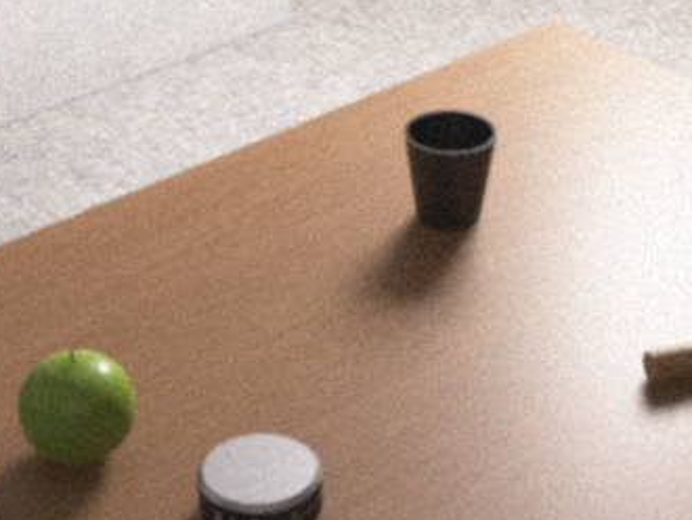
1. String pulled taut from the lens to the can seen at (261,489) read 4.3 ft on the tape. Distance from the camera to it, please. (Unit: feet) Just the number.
4.3
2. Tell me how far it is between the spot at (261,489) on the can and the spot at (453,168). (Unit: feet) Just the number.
1.4
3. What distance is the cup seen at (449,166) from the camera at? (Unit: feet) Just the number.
5.3
